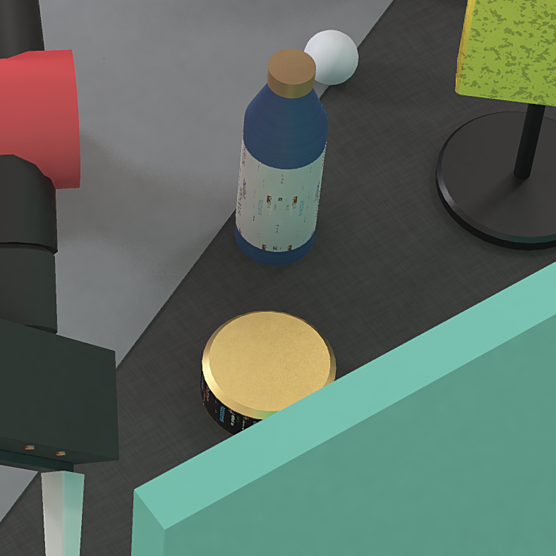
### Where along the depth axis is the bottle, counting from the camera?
1.63 m

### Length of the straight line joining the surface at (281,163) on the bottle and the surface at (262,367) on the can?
0.13 m

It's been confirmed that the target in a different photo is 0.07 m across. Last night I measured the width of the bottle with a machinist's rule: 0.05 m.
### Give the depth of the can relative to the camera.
1.55 m

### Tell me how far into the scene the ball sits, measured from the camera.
1.71 m

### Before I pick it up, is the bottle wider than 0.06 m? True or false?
False

